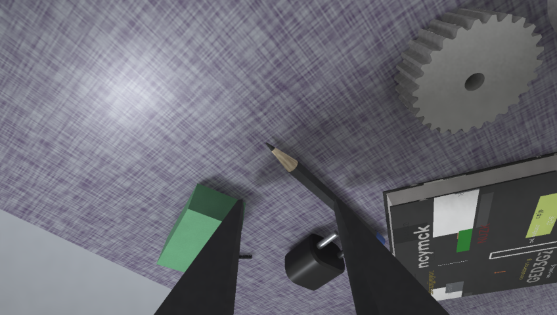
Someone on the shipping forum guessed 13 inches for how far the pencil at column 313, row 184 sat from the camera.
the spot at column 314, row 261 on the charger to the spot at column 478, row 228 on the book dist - 4.2 inches
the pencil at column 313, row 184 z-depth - 5.8 inches
